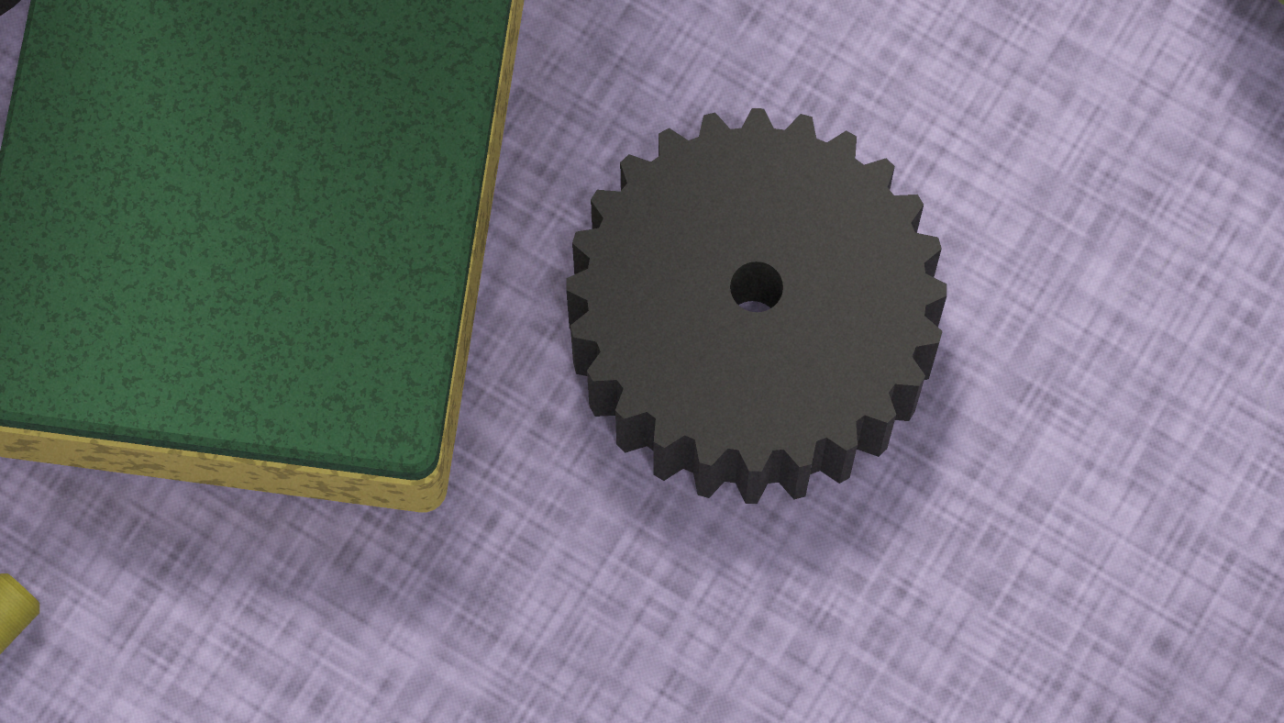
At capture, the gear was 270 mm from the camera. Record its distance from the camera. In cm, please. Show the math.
Depth ≈ 27.0 cm (as stated)
Answer: 27.0 cm
